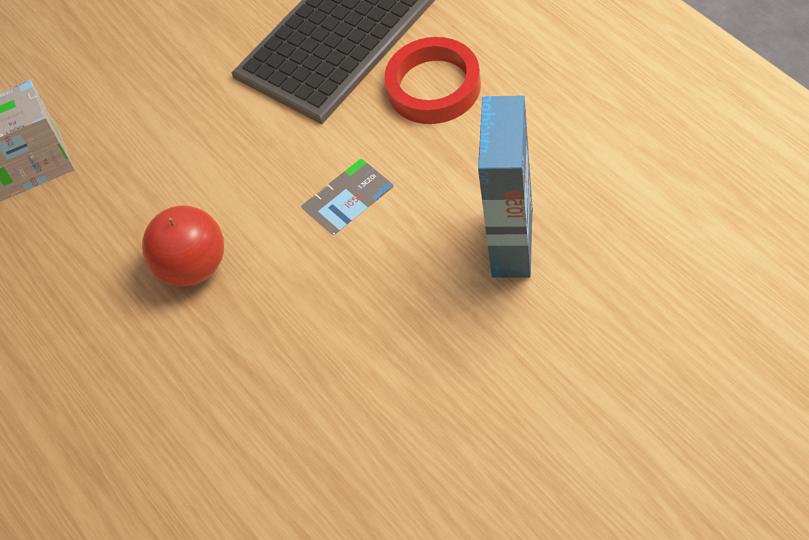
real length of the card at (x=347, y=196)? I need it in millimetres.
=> 85 mm
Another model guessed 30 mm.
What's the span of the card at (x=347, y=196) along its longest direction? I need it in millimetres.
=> 85 mm
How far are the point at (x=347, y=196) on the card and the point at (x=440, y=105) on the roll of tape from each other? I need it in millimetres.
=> 139 mm
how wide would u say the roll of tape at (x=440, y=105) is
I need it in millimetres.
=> 102 mm
